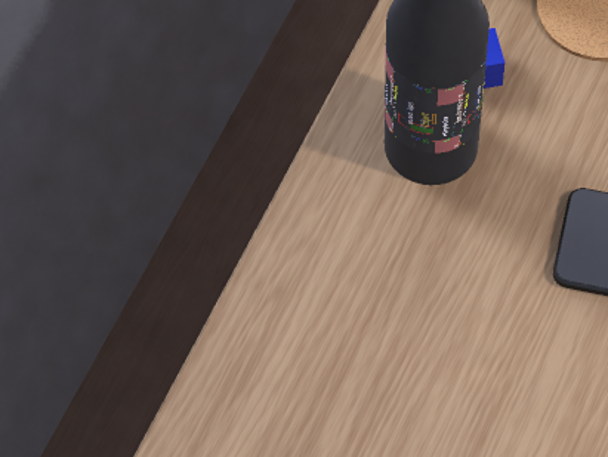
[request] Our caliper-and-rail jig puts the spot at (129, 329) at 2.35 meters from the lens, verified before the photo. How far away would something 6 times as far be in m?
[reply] Going by the figure you gave, it's 14.1 meters.
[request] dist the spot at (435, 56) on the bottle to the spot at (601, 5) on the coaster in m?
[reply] A string stretched from the spot at (435, 56) on the bottle to the spot at (601, 5) on the coaster would measure 0.22 meters.
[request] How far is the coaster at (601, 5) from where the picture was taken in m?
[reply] The camera is separated from the coaster at (601, 5) by 1.44 meters.
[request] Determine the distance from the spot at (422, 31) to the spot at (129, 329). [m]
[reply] Between the spot at (422, 31) and the spot at (129, 329), the distance is 1.15 meters.
